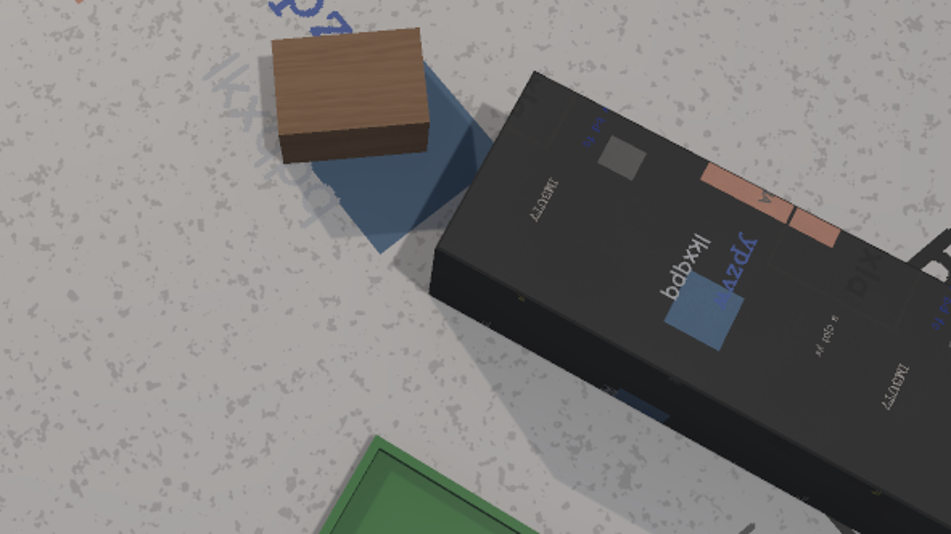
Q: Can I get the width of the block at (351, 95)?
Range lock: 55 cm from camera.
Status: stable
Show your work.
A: Distance from the camera = 55.0 cm (given)
Edges: (275, 102), (424, 89)
Apparent size = √((424 − 275)² + (102 − 89)²) = 150 px
Focal length ≈ 1670 px
True size = distance from the camera × apparent size / focal length = 55.0 × 150 / 1670 = 4.9 cm
